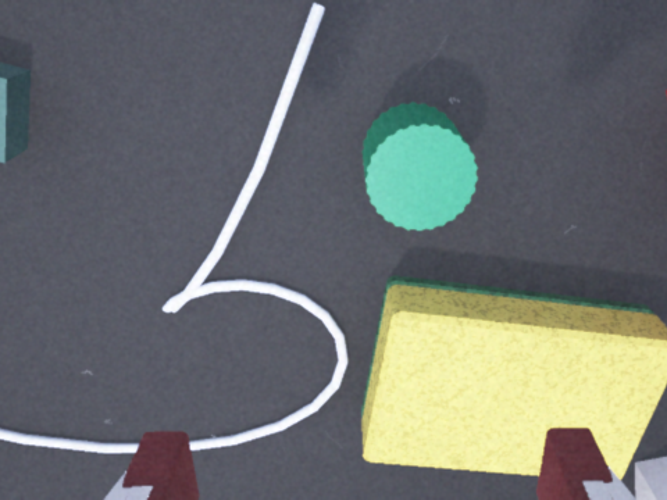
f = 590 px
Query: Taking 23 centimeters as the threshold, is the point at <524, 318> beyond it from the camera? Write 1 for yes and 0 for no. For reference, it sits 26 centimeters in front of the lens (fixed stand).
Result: 1.
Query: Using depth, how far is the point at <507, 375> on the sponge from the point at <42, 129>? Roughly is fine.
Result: About 23 centimeters.
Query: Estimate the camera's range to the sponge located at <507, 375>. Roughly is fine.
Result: About 26 centimeters.
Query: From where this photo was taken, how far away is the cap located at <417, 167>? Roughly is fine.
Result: About 22 centimeters.
